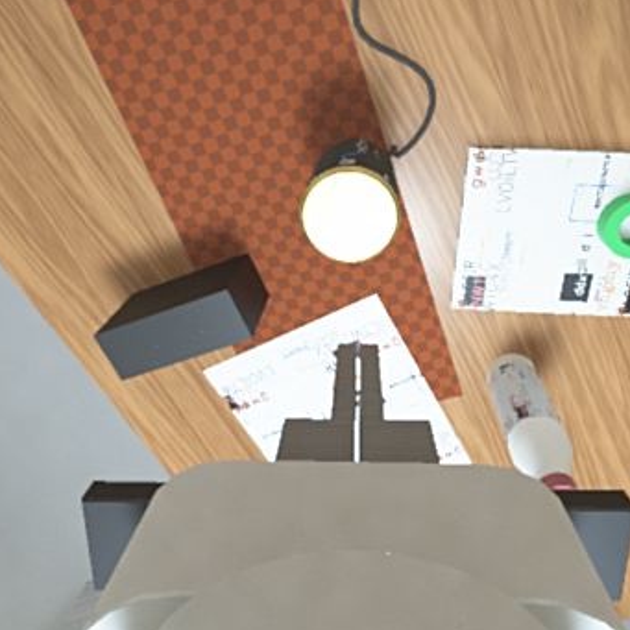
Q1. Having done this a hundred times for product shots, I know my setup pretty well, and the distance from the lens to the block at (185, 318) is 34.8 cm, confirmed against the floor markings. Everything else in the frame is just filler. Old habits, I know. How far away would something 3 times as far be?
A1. 104.4 cm

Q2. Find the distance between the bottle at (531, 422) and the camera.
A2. 34.3 cm

